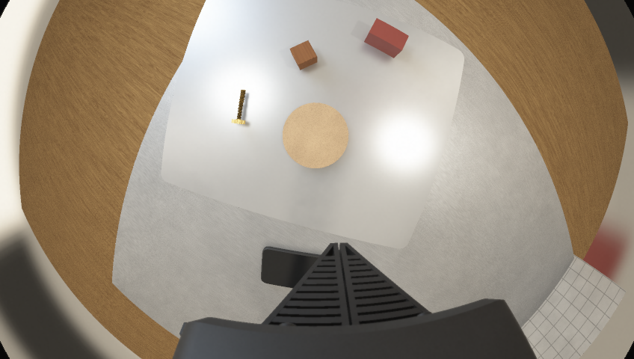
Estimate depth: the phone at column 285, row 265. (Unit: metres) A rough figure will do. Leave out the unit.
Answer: 0.33
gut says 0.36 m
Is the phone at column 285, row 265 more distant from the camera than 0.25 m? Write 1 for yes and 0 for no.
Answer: 1
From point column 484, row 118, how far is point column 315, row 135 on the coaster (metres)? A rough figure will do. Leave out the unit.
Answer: 0.28
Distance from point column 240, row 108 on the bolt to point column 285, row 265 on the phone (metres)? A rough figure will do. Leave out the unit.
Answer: 0.24
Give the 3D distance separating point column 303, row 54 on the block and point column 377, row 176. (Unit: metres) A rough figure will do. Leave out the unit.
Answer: 0.19
